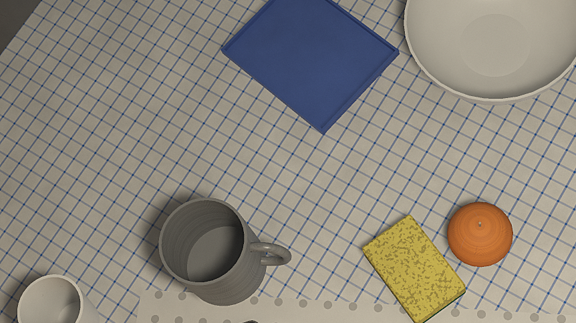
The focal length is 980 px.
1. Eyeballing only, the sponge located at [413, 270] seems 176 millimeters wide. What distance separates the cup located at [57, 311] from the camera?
About 1076 millimeters.
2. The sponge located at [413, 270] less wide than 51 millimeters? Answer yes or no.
No
